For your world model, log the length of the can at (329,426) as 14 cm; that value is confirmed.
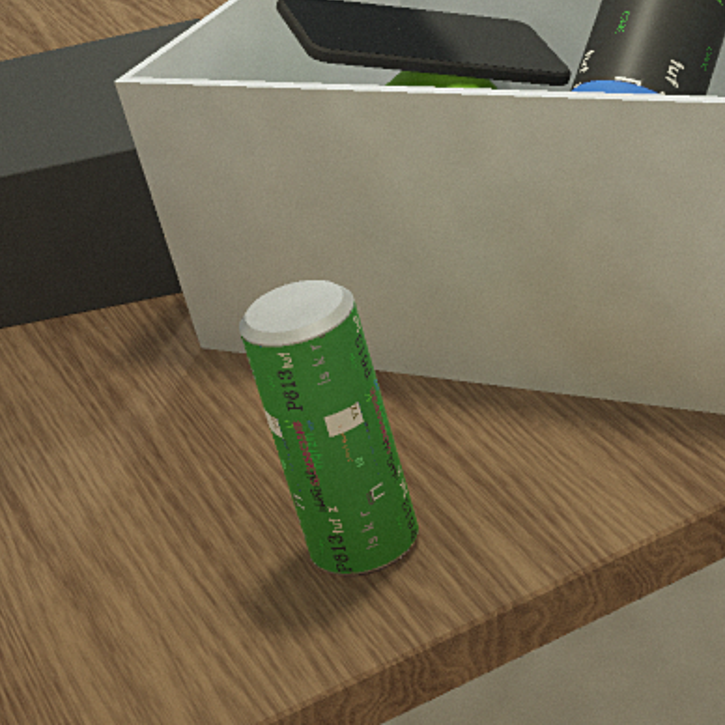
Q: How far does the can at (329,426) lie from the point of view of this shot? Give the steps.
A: Real size ≈ 14.0 cm (your figure)
Opposite edges: (287, 284), (370, 573)
Apparent size = √((370 - 287)² + (573 - 284)²) = 301 px
Focal length ≈ 2120 px
Distance from the camera = focal length · real size / apparent size = 2120 · 14.0 / 301 = 98.6 cm
